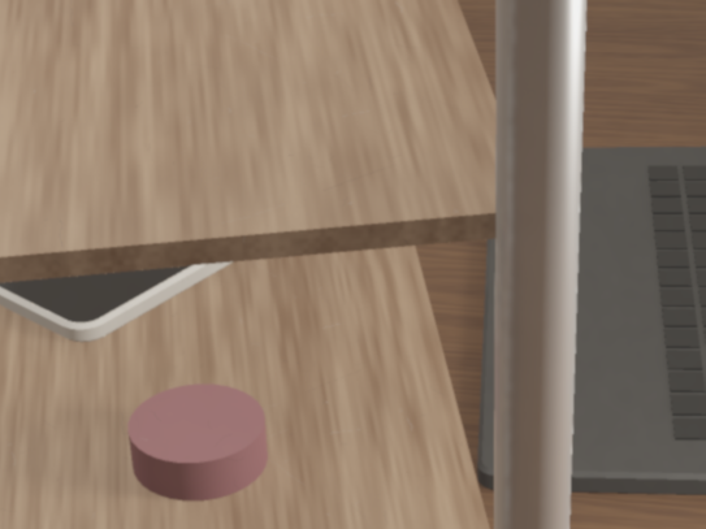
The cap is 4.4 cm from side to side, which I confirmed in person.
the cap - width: 4.4 cm
